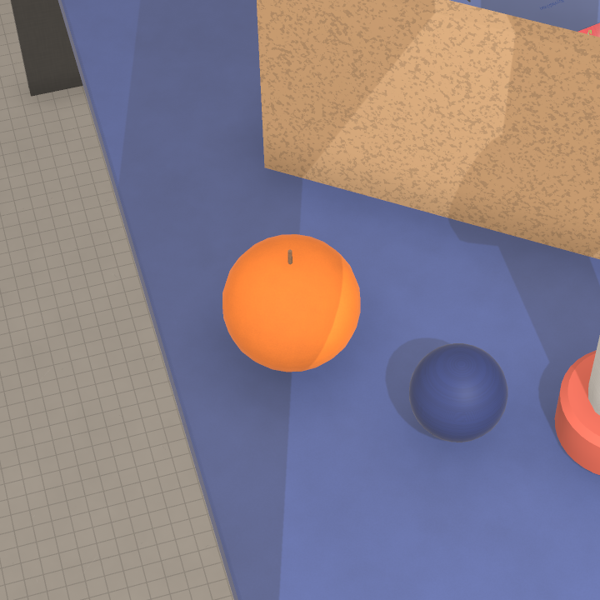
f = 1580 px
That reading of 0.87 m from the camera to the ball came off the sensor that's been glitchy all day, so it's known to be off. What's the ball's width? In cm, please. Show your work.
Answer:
Depth: about 89.2 cm
Edge pixels: (409, 392), (507, 392)
Size in pixels = 507 - 409 = 98 px
Actual size = depth * size in pixels / focal length = 89.2 * 98 / 1580 = 5.5 cm
